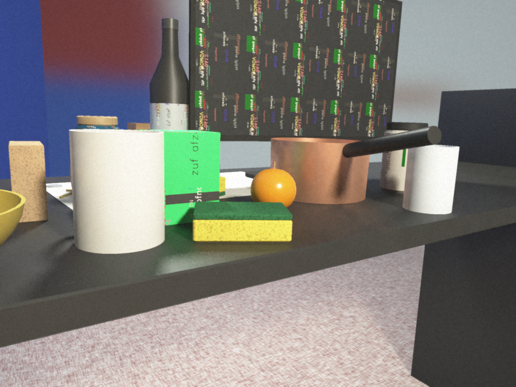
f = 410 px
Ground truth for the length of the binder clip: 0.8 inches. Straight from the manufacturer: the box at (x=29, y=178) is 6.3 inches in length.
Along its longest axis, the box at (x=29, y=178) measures 6.3 inches.
